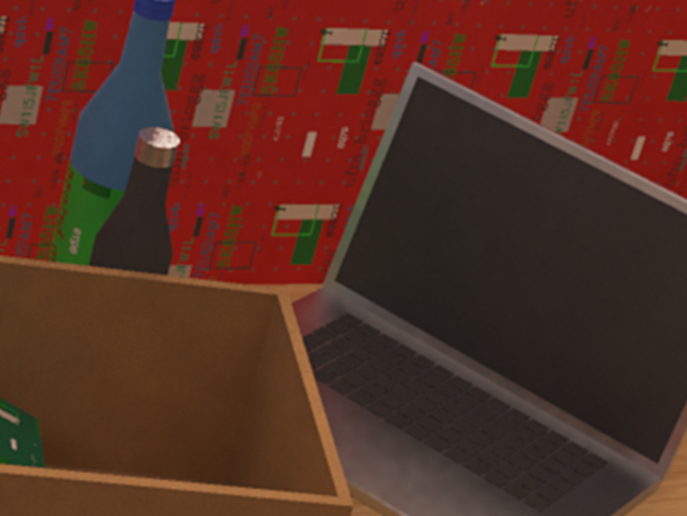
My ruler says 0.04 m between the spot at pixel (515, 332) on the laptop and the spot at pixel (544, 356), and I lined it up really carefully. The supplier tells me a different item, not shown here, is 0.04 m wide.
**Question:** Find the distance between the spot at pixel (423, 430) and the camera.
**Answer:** about 2.4 m

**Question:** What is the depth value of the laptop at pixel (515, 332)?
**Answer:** about 2.5 m

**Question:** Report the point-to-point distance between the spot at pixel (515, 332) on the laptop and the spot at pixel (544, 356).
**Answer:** 0.04 m

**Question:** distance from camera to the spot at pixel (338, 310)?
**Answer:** about 2.57 m

